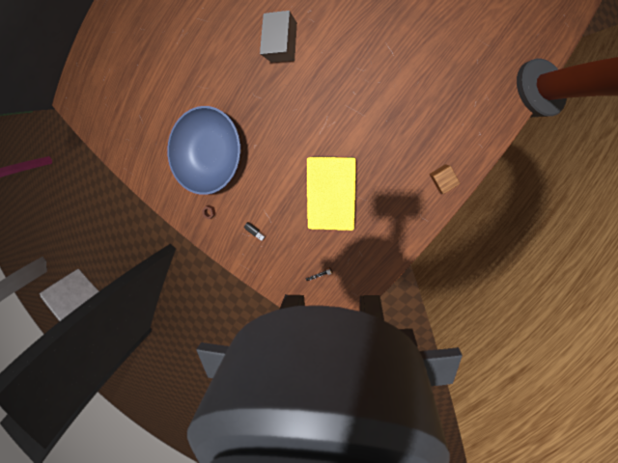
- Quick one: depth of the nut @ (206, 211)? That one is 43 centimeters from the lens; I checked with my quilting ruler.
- 43 centimeters
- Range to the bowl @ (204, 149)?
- around 39.6 centimeters
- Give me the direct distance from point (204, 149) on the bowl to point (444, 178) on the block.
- around 35.2 centimeters
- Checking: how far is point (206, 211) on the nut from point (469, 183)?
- around 40.7 centimeters
